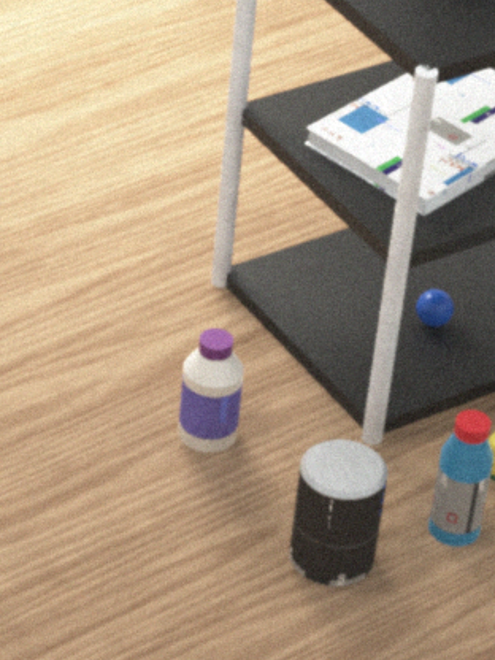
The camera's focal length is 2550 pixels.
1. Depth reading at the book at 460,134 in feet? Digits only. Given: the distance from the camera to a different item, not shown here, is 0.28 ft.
7.6
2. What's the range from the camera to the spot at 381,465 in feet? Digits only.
7
